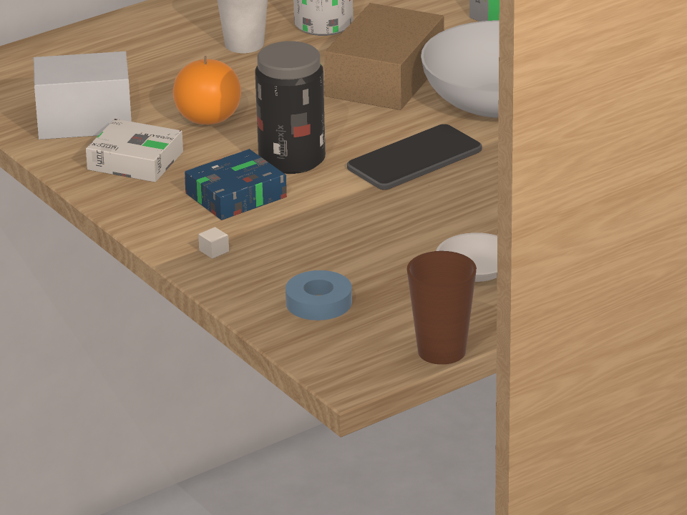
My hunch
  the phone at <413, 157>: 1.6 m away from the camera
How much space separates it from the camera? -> ~3.4 m.
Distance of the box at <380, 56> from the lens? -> ~3.5 m.
